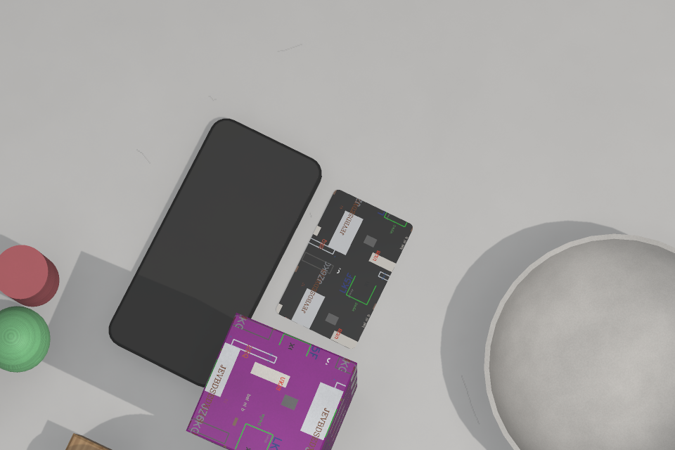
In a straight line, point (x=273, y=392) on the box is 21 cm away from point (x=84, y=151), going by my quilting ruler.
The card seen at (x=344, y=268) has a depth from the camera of 84.5 cm.
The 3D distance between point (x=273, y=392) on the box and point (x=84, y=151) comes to 21 cm.
